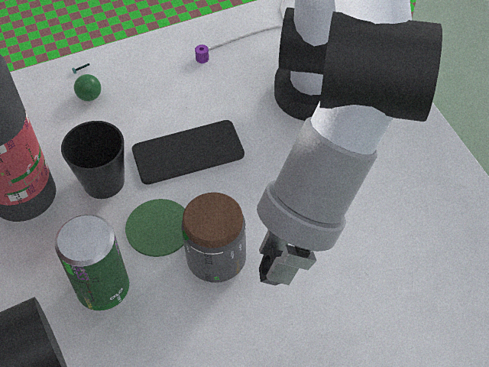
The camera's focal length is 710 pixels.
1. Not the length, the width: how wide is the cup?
76 millimeters.
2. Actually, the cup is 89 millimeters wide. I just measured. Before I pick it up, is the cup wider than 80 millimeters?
Yes.
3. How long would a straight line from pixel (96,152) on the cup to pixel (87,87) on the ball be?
139 millimeters.
